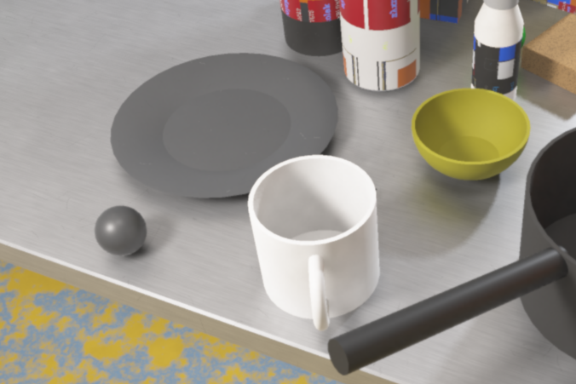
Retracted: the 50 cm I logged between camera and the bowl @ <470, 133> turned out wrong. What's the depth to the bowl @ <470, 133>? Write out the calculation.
Actual size ≈ 10.0 cm
Edge pixels: (412, 134), (529, 134)
Size in the image = 529 - 412 = 117 px
Focal length ≈ 850 px
Depth = focal length · actual size / size in the image = 850 · 10.0 / 117 = 72.6 cm
